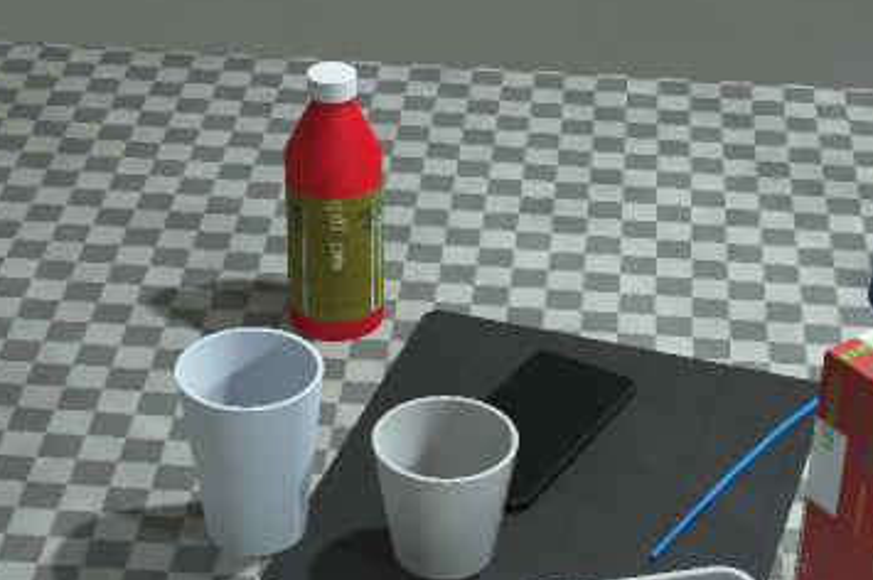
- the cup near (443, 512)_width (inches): 2.7
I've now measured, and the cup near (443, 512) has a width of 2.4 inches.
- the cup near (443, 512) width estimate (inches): 2.4
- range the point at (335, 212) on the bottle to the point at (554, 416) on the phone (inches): 6.6
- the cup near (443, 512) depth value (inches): 41.5
